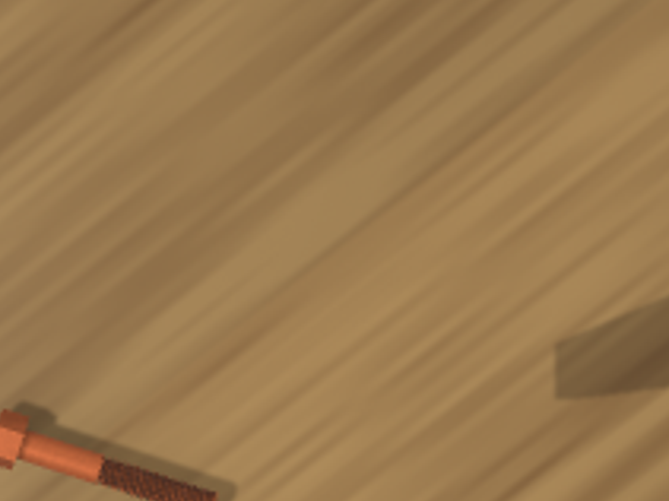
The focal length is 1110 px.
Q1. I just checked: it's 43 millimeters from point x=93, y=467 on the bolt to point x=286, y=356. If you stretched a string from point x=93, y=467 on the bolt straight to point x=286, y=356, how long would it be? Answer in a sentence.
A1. It's 43 millimeters.

